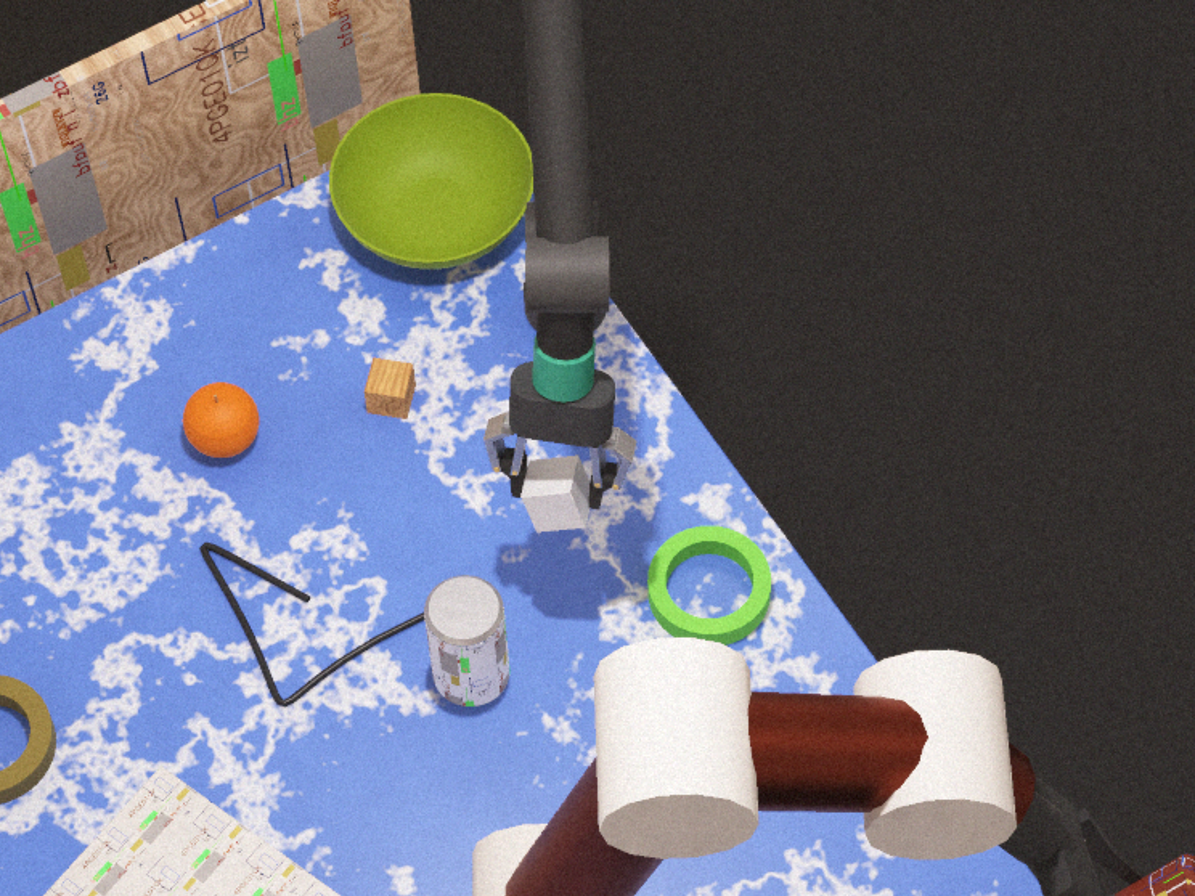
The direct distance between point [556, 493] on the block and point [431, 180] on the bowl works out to 51 cm.
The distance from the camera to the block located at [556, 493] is 258 cm.
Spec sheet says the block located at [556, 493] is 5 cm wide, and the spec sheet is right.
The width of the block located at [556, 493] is 5 cm.
